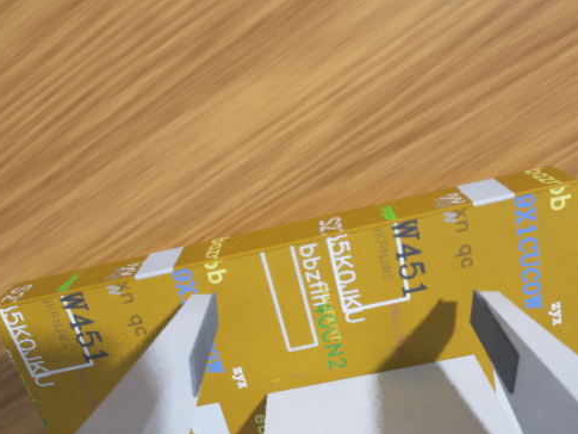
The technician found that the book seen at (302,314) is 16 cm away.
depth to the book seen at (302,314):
16 cm
